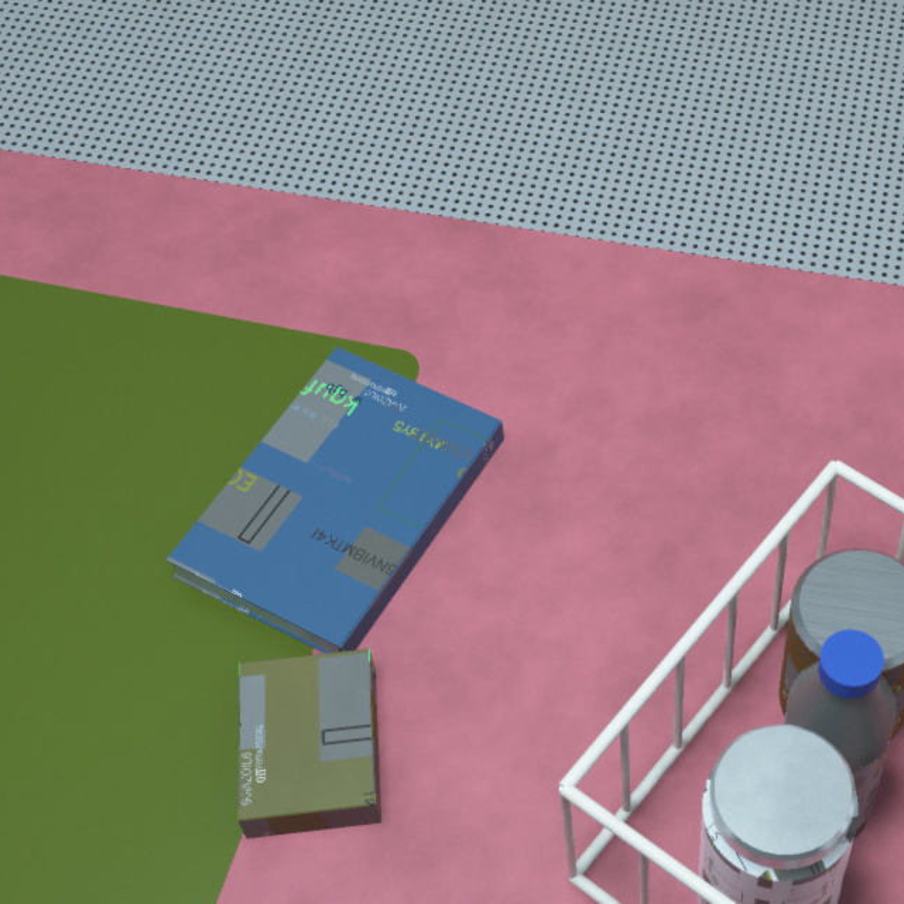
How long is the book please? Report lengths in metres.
The longest visible dimension of the book is 0.18 m.
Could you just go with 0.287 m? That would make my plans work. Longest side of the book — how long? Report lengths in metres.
The longest visible dimension of the book is 0.18 m.
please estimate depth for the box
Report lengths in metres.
The camera is separated from the box by 0.951 m.
